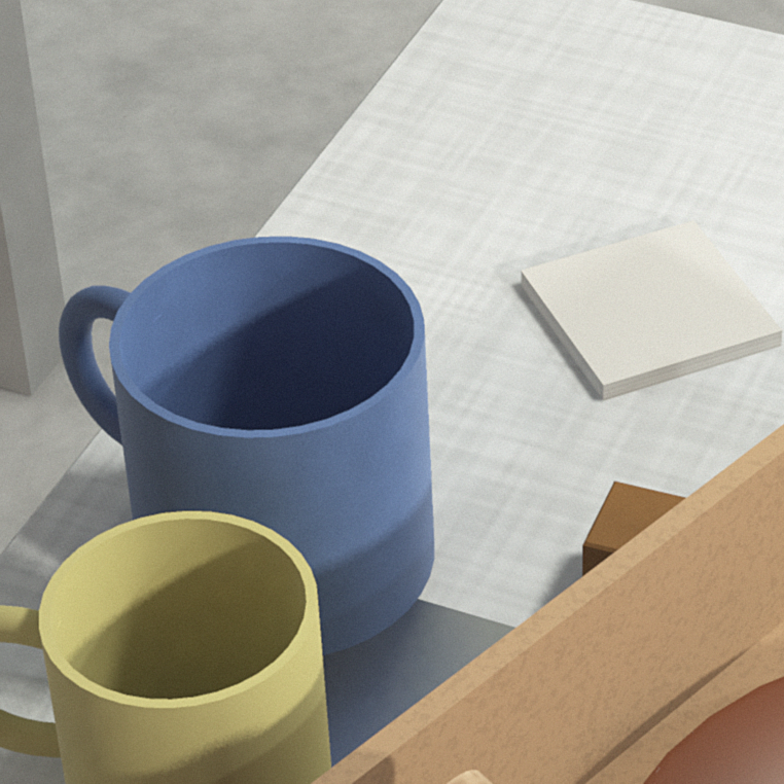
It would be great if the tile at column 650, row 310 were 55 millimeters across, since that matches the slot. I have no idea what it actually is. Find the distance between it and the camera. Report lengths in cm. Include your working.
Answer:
Actual span: about 6.8 cm
Edge pixels: (558, 336), (741, 280)
Span in pixels = sqrt((741 - 558)^2 + (336 - 280)^2) = 191 px
Focal length: about 2990 px
Distance = focal length * actual span / span in pixels = 2990 * 6.8 / 191 = 106.5 cm
